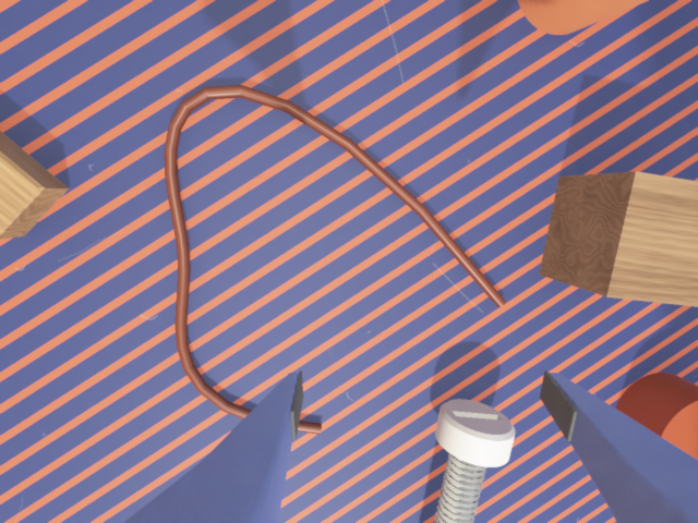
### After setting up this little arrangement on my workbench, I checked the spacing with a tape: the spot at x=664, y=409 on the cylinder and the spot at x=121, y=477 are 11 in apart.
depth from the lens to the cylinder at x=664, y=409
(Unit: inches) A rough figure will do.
Around 8 in.

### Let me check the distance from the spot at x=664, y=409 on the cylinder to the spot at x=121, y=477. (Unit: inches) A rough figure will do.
11 in.

